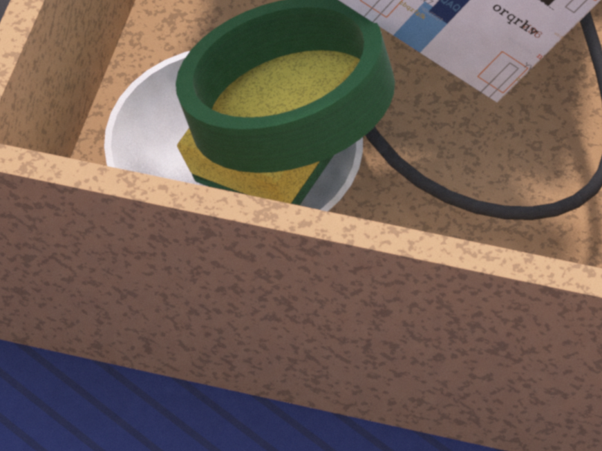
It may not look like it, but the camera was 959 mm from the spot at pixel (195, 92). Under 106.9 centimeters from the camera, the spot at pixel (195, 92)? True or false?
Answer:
True
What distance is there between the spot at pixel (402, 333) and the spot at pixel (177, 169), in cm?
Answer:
Approximately 17.8 centimeters
